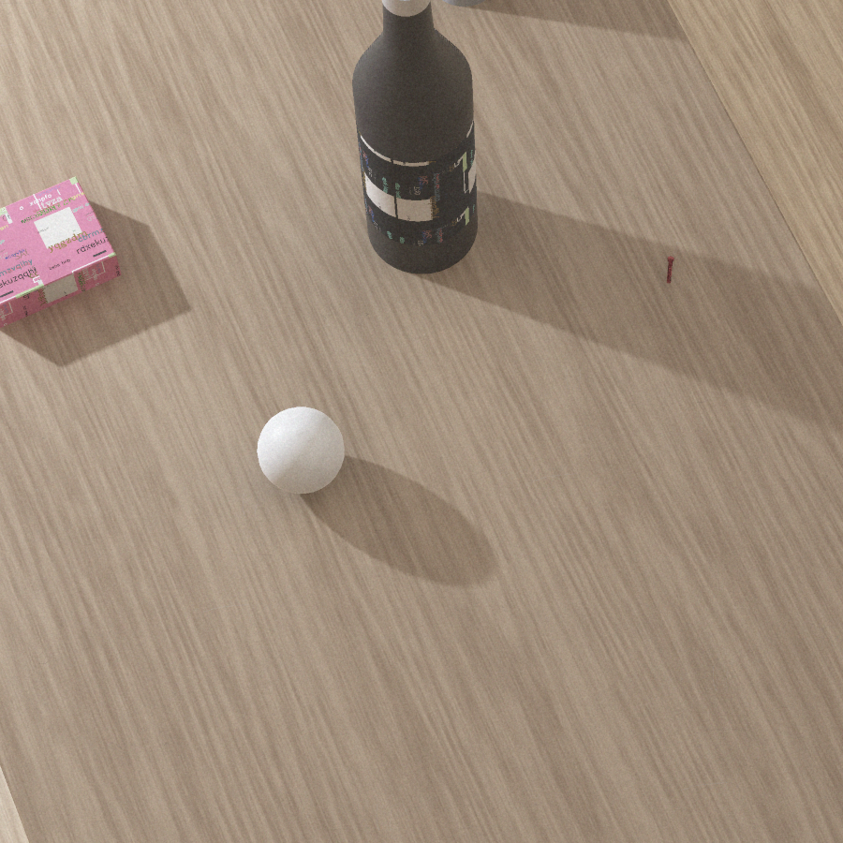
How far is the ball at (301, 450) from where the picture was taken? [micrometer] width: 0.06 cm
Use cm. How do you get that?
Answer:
0.06 cm can't be right, so I'll go by the picture.
True size ≈ 5.6 cm
Edges: (258, 450), (344, 450)
Size in the image = 344 − 258 = 86 px
Focal length ≈ 2960 px
Depth = focal length × true size ÷ size in the image = 2960 × 5.6 ÷ 86 = 192.7 cm
